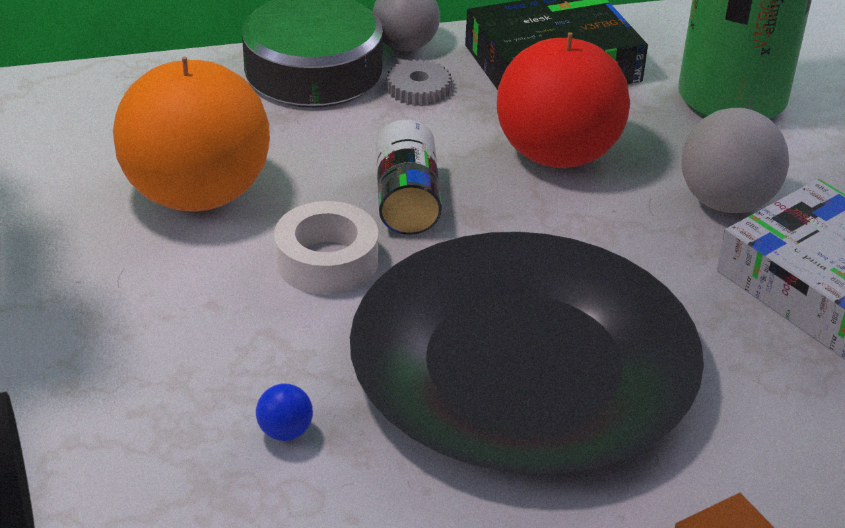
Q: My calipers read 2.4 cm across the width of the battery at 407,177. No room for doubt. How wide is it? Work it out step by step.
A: Physical span = 2.4 cm (your figure)
No estimate is needed, so the answer is 2.4 cm.
